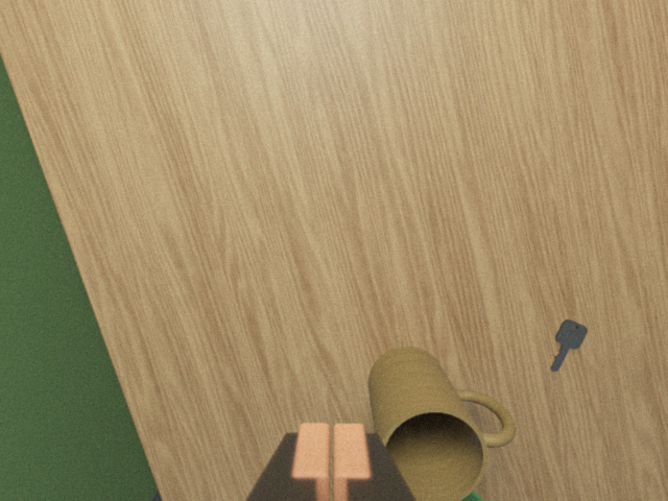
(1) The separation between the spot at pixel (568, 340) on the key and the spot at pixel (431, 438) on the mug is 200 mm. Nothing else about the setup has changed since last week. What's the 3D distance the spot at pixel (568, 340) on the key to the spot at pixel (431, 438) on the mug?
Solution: It comes to 200 mm.
